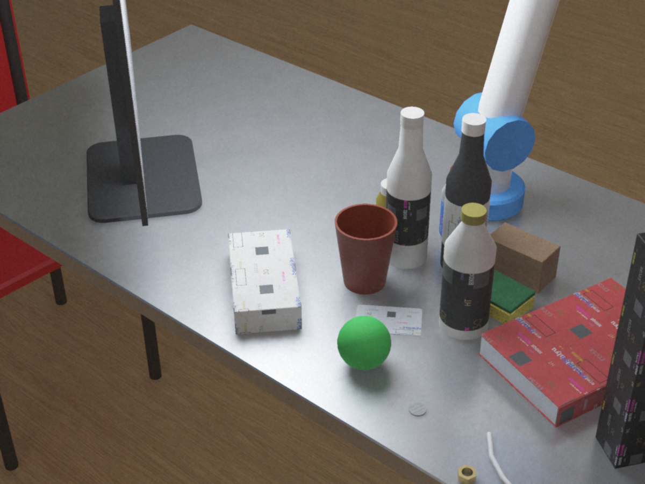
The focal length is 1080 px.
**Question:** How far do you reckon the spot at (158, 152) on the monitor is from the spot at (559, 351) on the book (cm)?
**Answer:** Roughly 74 cm.

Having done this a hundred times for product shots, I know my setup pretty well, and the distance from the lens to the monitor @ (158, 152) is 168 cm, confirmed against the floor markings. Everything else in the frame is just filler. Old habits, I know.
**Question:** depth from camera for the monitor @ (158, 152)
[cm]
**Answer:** 168 cm.

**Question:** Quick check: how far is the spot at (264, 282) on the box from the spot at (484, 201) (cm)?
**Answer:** Roughly 30 cm.

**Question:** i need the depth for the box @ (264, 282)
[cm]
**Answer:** Roughly 138 cm.

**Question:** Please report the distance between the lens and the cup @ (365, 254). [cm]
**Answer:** Roughly 136 cm.

